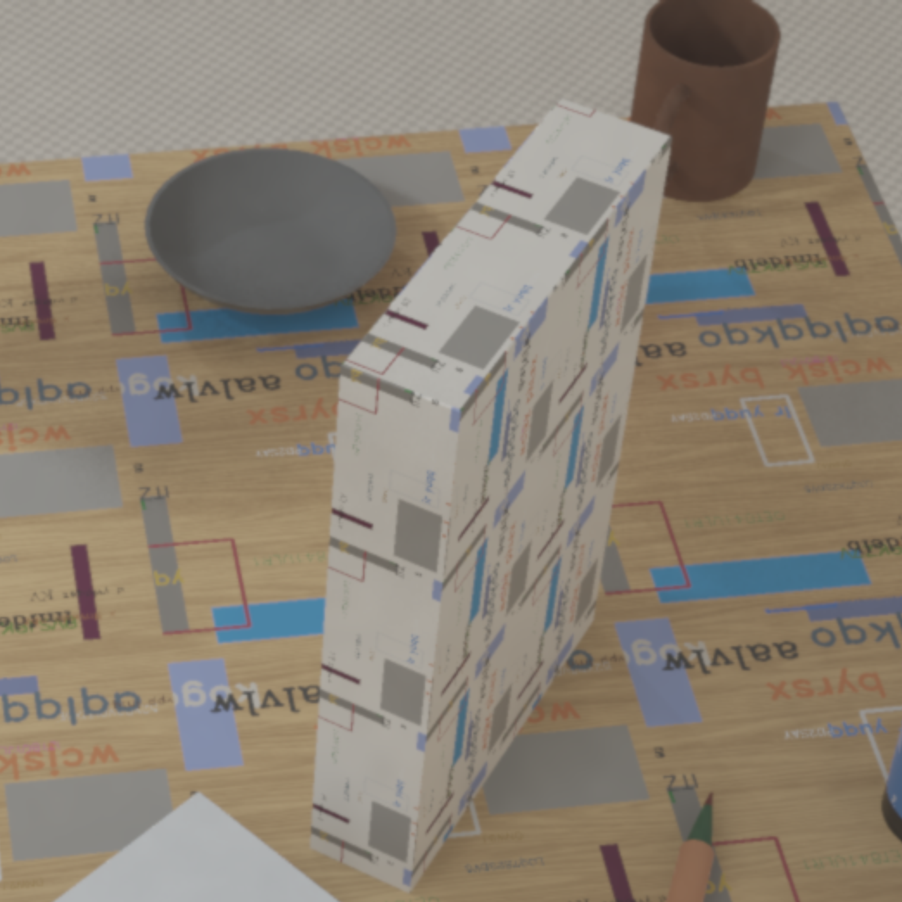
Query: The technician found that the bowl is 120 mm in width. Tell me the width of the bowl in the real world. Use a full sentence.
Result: Measured across, the bowl comes to 120 mm.
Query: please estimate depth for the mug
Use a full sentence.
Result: Along the camera's viewing axis, the mug is 1390 mm out.
